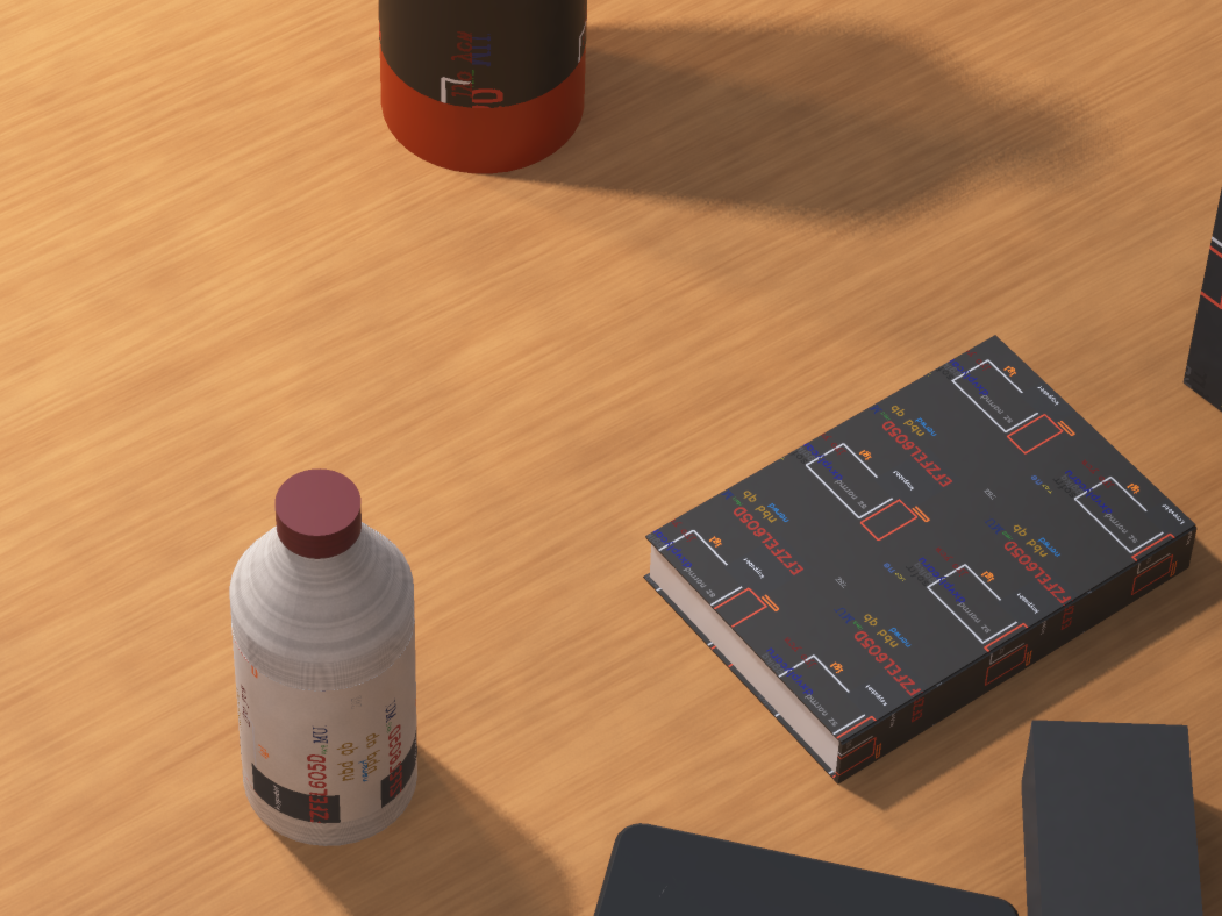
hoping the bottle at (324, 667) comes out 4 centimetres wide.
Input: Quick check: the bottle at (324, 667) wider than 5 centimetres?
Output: Yes
